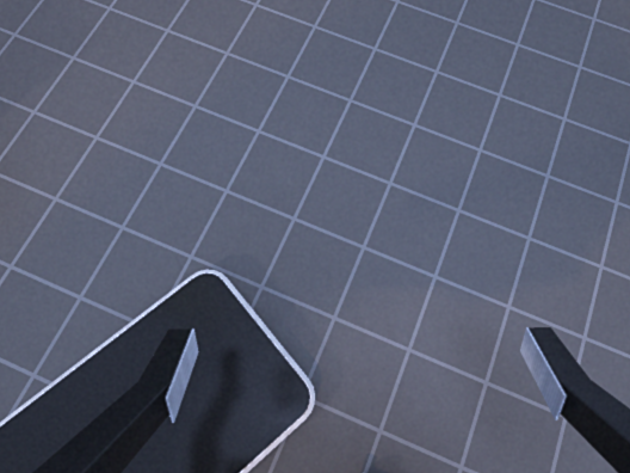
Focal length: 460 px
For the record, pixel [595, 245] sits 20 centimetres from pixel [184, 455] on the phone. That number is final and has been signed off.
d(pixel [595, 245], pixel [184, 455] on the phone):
20 centimetres.
